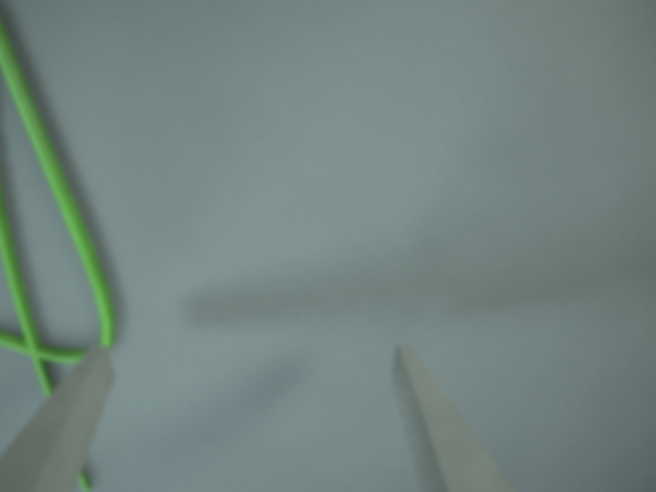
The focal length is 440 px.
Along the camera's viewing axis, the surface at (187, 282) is 15 cm out.
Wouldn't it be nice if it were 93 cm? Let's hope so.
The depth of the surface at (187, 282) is 15 cm.
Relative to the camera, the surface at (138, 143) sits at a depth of 13 cm.
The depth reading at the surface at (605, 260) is 17 cm.
